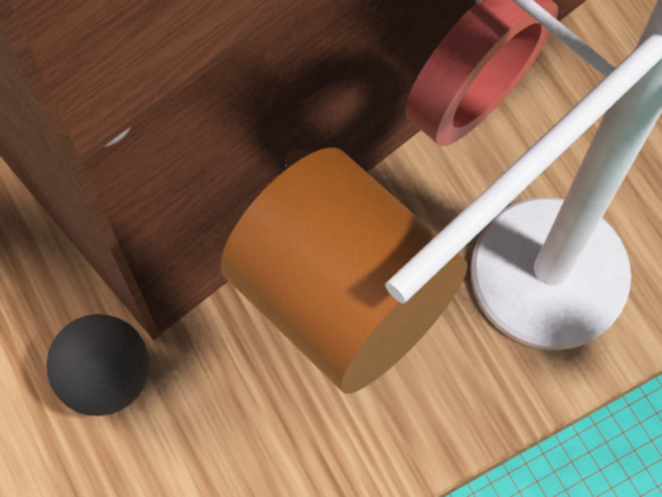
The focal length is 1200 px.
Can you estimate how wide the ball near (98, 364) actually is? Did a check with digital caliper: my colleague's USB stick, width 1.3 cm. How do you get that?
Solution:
Depth ≈ 77.2 cm
Opposite edges: (46, 364), (149, 364)
Apparent size = 149 - 46 = 103 px
Real size = depth × apparent size / focal length = 77.2 × 103 / 1200 = 6.6 cm
